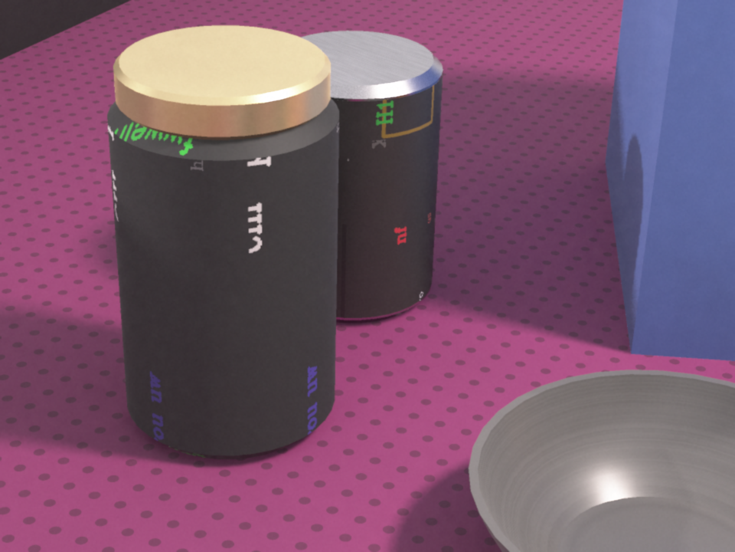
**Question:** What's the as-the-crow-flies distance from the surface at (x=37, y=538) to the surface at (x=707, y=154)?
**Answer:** Estimated: 29.1 cm.

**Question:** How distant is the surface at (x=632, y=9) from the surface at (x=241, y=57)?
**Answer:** Roughly 26.6 cm in a straight line.

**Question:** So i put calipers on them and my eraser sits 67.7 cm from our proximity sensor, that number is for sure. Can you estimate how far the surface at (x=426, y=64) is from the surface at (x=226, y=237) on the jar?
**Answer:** 15.1 cm

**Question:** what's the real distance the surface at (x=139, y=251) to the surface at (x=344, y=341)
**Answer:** Somewhere around 13.7 cm.

